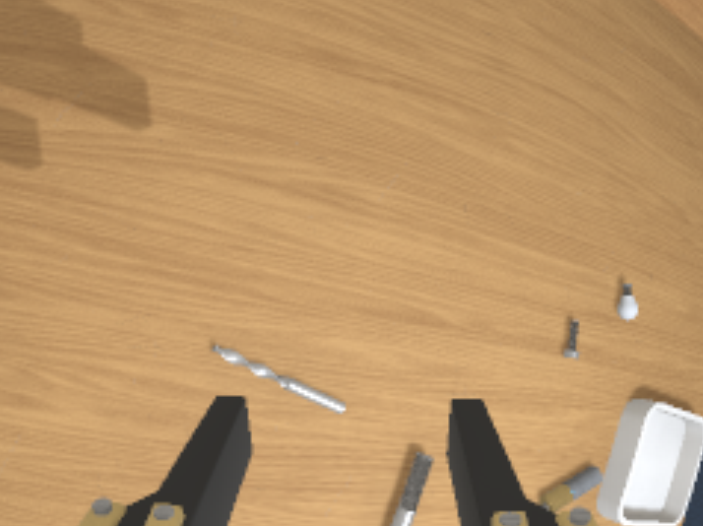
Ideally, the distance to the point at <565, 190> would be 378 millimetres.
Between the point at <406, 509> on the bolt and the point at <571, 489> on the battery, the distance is 179 millimetres.
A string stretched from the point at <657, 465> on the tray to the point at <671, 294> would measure 201 millimetres.
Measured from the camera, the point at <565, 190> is 475 millimetres away.
